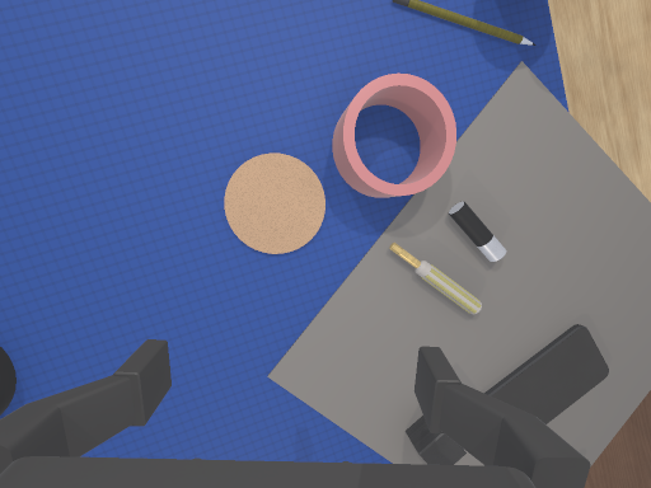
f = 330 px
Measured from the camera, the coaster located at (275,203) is 295 mm away.
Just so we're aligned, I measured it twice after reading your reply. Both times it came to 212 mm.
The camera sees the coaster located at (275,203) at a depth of 212 mm.
